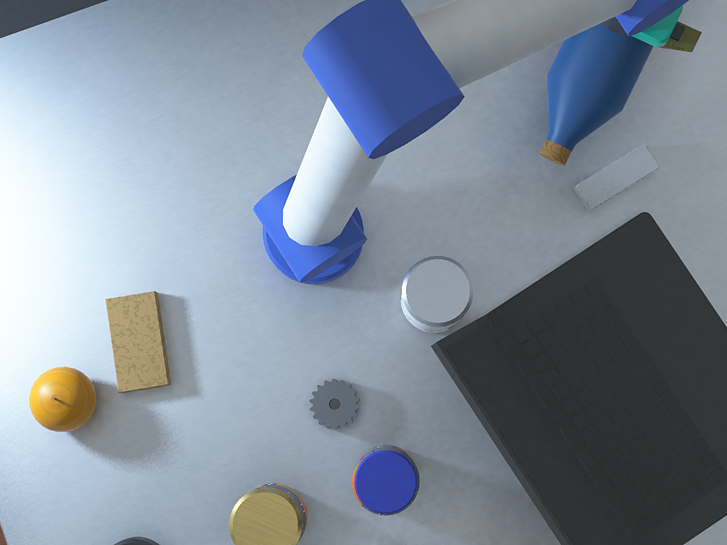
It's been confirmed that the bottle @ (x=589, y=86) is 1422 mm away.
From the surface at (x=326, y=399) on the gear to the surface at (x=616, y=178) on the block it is 401 mm.
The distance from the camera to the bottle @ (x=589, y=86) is 1422 mm.
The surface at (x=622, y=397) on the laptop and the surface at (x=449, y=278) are 249 mm apart.
